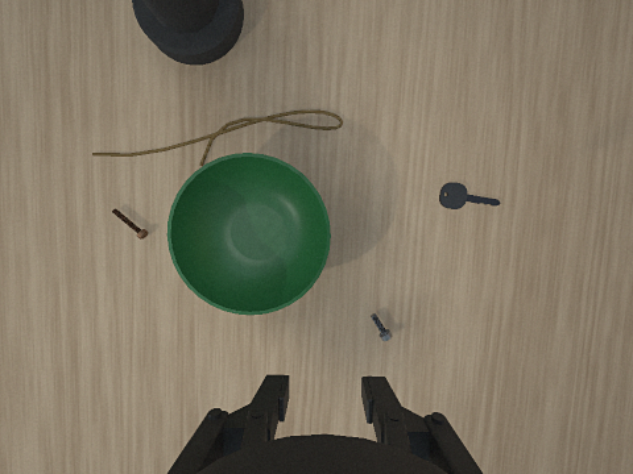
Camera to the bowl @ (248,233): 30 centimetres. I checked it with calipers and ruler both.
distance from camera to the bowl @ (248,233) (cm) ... 30
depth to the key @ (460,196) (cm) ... 29.9
